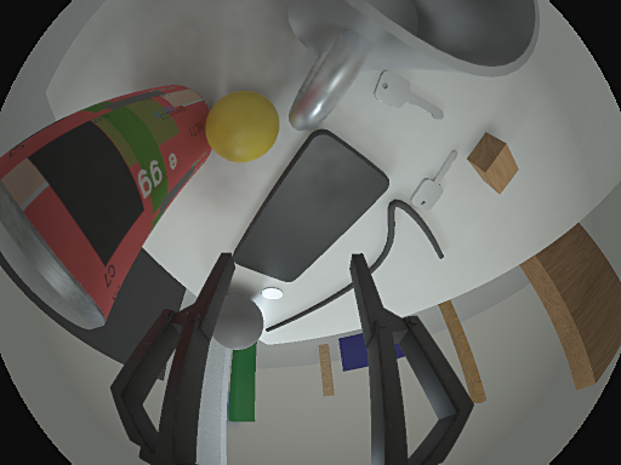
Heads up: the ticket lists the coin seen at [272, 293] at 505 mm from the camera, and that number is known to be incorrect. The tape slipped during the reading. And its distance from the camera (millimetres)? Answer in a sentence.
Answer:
I'd say 233 mm.
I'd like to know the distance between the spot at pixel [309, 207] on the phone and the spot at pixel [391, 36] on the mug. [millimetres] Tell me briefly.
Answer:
Somewhere around 125 mm.
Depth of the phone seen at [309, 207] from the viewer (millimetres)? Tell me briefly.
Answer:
About 149 mm from the camera.
